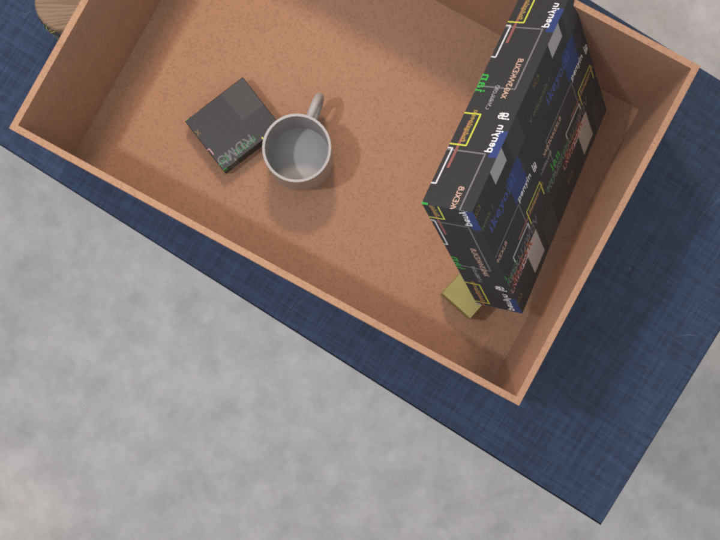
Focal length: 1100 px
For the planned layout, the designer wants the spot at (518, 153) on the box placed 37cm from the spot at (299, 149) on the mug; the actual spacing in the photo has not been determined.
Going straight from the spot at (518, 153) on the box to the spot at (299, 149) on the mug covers 35cm.
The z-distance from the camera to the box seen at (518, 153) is 109.2cm.
